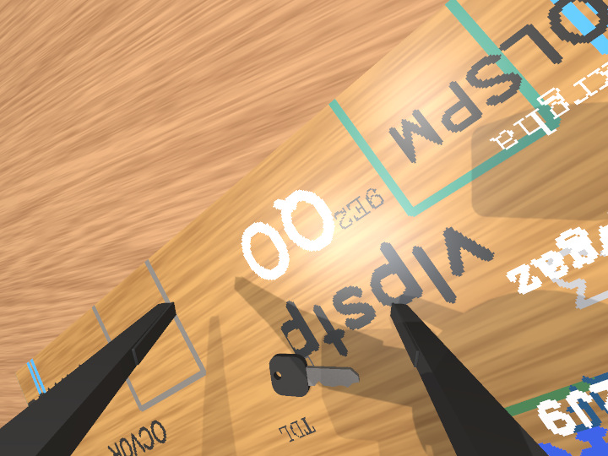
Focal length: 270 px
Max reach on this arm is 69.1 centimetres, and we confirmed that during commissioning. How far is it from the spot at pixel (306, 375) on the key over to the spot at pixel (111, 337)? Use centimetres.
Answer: ~13.2 centimetres
